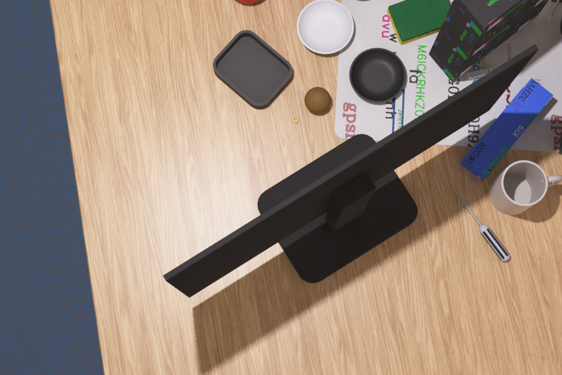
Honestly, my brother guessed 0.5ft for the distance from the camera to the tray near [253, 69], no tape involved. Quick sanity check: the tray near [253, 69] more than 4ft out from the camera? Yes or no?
yes

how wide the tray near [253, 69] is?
Probably around 0.4ft.

